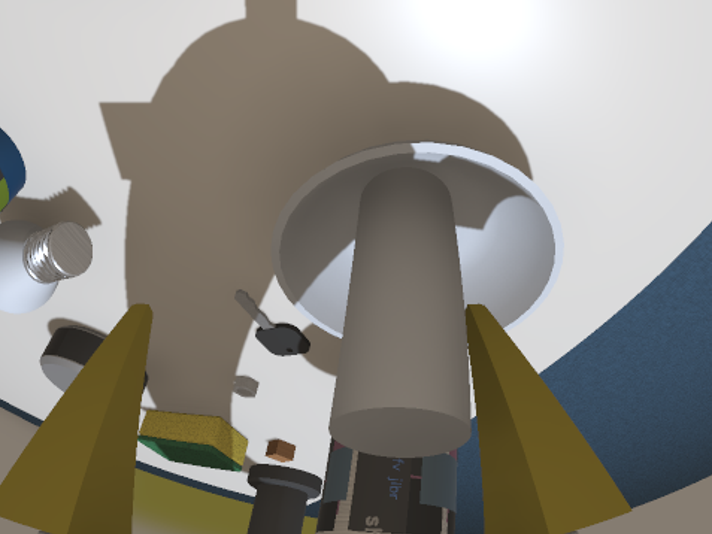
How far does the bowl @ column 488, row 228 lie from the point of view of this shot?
154 mm
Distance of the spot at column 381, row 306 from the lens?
100 mm
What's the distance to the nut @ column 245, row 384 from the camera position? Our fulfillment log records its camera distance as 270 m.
It looks closer to 267 mm, so I'd double-check that 270 m.
